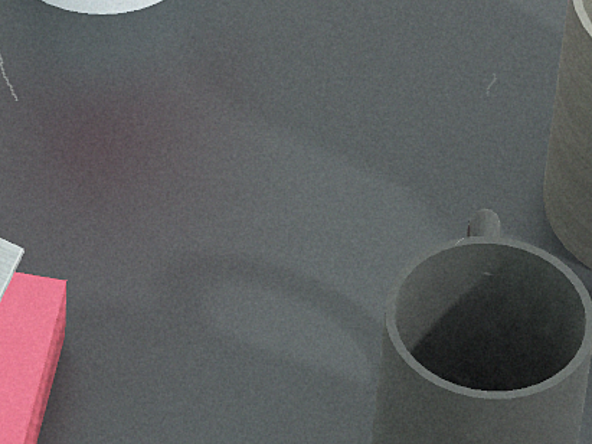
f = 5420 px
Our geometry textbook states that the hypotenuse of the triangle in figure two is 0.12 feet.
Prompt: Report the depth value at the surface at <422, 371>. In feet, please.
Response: 6

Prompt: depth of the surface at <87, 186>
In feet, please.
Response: 6

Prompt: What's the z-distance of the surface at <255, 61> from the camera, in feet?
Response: 6

